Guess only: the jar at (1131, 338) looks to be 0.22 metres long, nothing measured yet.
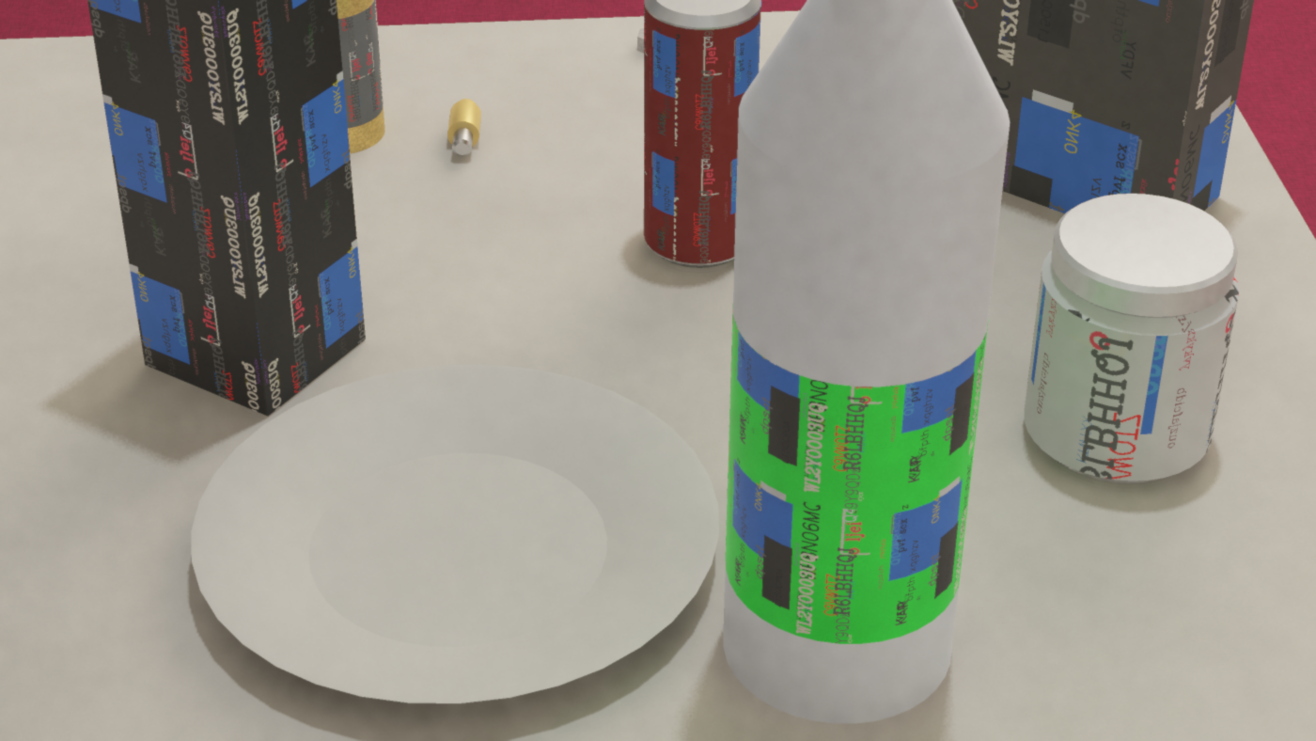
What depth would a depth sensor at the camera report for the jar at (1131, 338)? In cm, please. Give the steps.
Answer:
Actual size: about 12.0 cm
Opposite edges: (1107, 481), (1154, 196)
Size in the image = sqrt((1154 - 1107)^2 + (481 - 196)^2) = 289 px
Focal length: about 2280 px
Distance = focal length * actual size / size in the image = 2280 * 12.0 / 289 = 94.7 cm
